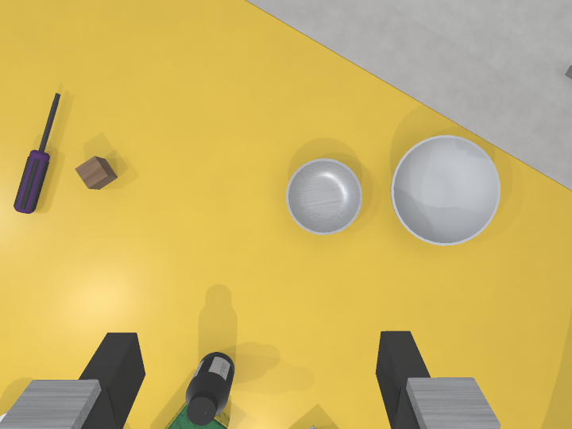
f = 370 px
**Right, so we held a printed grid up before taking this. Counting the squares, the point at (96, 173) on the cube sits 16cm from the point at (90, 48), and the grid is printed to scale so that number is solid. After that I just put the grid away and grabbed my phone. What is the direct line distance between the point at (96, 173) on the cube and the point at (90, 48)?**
16cm

